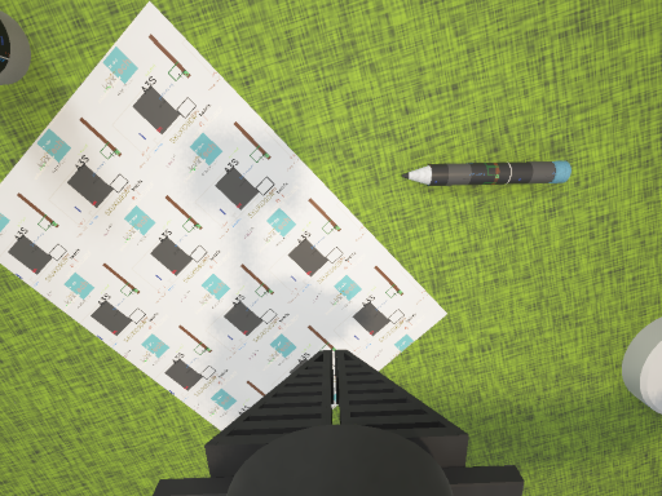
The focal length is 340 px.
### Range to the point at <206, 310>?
264 millimetres.

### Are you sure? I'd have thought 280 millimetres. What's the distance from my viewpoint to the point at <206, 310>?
264 millimetres.

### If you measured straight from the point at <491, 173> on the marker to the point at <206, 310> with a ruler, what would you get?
231 millimetres.

